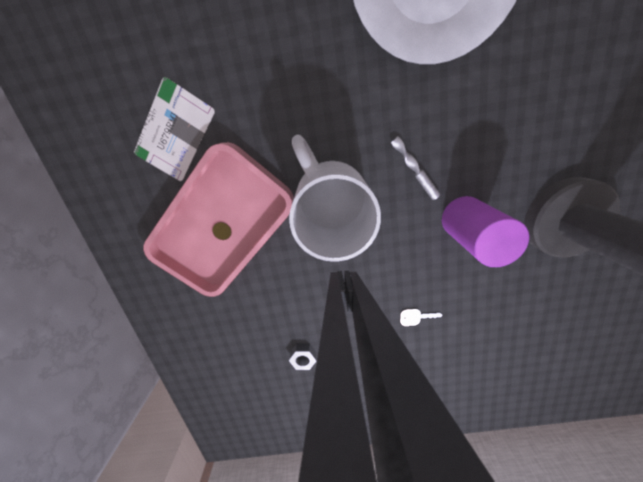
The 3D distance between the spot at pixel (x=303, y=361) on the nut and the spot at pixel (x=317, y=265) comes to 15.3 centimeters.
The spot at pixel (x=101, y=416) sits 56 centimeters from the camera.
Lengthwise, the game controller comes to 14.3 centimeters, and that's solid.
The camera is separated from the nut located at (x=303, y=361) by 40.9 centimeters.
